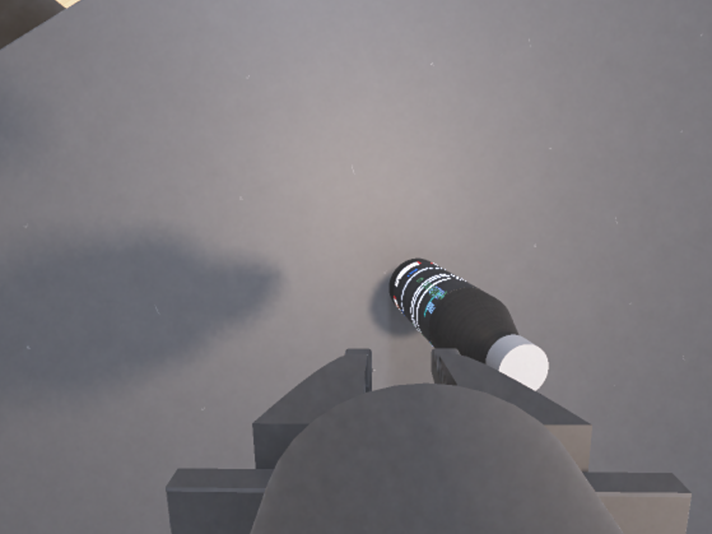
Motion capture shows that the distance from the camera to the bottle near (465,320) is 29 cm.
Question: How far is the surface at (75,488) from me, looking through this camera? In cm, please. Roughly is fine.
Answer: roughly 43 cm

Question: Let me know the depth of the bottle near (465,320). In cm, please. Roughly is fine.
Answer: 29 cm

